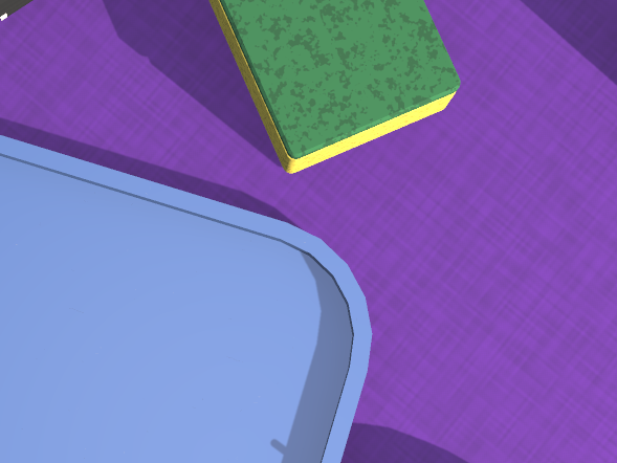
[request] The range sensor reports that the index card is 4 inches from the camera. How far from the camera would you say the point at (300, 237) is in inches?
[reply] 27 inches
